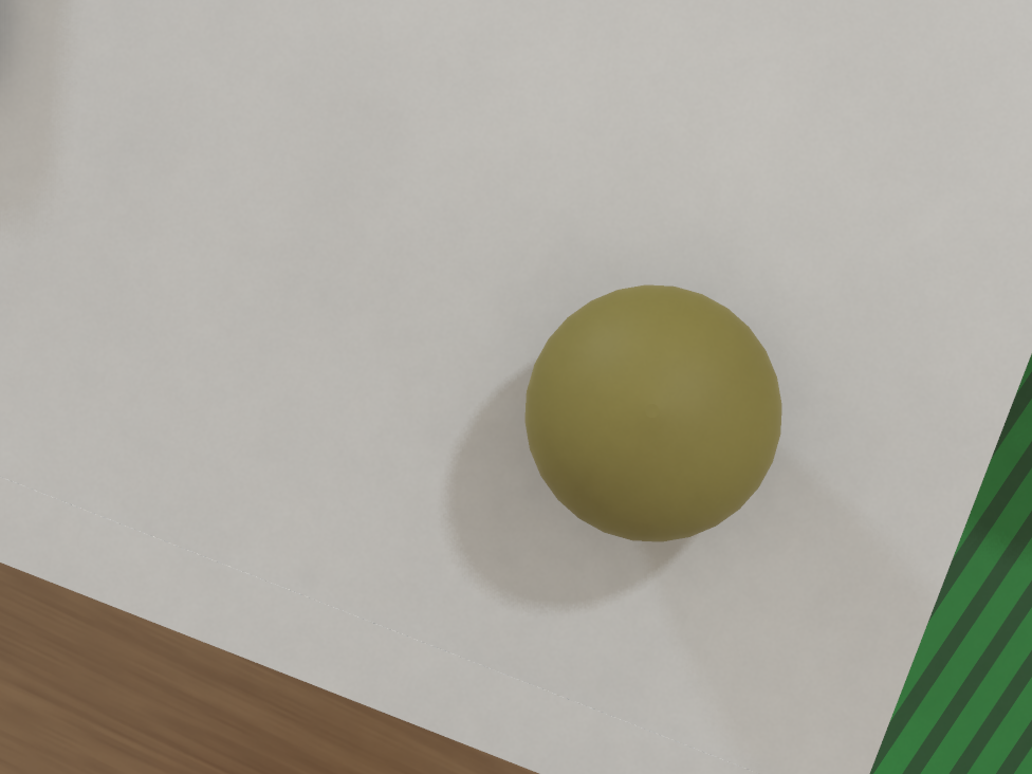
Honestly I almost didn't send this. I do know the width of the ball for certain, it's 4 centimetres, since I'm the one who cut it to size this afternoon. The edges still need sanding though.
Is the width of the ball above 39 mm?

Yep

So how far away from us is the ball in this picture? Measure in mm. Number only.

289

